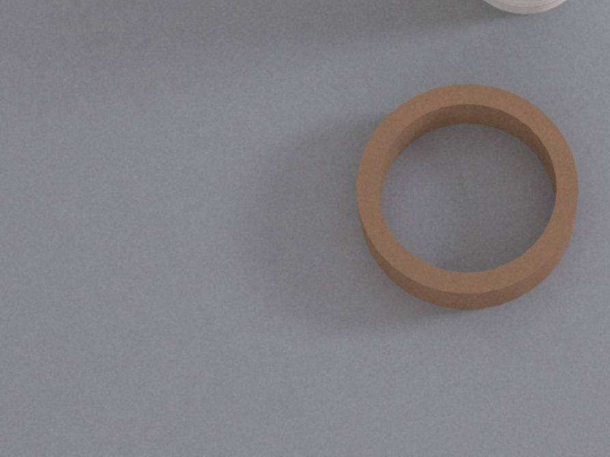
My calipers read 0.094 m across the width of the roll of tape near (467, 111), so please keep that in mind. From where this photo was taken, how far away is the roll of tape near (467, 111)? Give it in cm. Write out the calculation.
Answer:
True span = 9.4 cm (from the question)
Edges: (356, 196), (577, 196)
Apparent span = 577 − 356 = 221 px
Focal length ≈ 2410 px
Depth = focal length × true span / apparent span = 2410 × 9.4 / 221 = 102.5 cm
